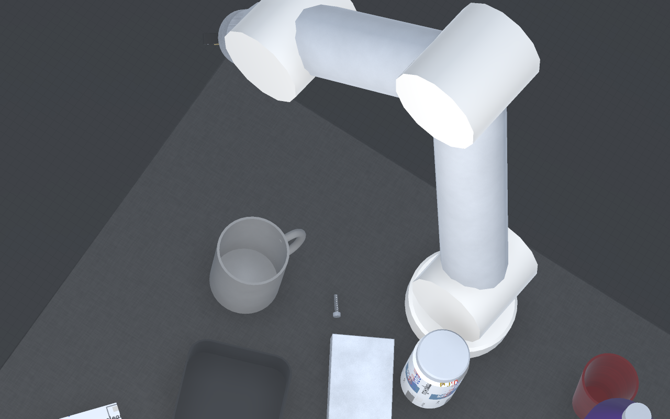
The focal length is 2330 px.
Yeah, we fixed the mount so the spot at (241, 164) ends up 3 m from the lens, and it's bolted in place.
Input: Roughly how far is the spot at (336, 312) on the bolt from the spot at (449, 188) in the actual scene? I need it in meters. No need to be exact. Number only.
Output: 0.4
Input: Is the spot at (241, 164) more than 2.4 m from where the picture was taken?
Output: Yes.
